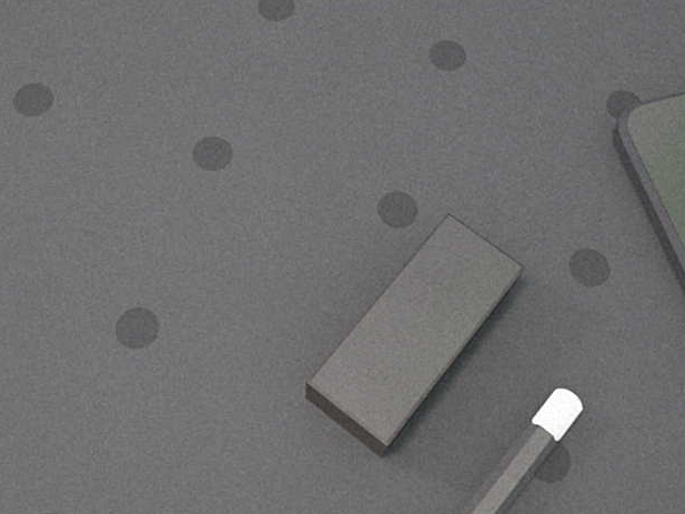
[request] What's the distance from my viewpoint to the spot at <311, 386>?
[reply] about 21 centimetres
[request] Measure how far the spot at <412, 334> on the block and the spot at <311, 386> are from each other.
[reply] about 3 centimetres
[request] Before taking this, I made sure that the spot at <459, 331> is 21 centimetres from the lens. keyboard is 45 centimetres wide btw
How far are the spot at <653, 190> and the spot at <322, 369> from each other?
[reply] about 10 centimetres
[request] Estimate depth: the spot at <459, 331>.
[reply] 21 centimetres
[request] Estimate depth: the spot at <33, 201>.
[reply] about 24 centimetres
